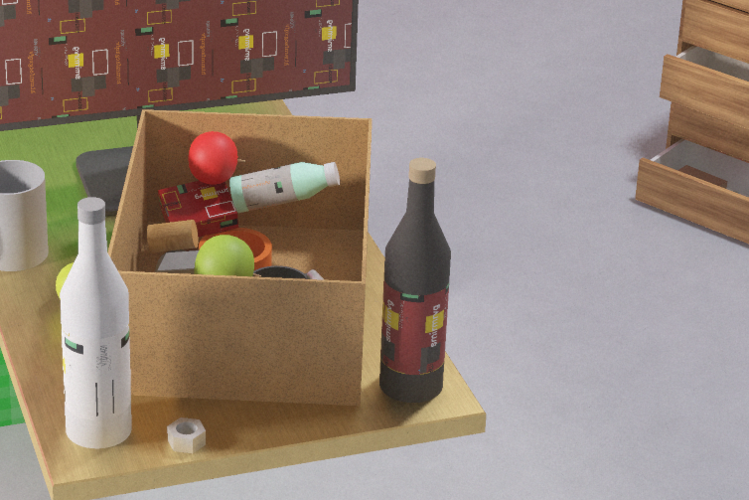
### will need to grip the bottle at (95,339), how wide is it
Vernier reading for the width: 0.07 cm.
It looks closer to 0.07 m, so I'd double-check that 0.07 cm.

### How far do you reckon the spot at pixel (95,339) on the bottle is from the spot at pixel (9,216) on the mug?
about 0.41 m

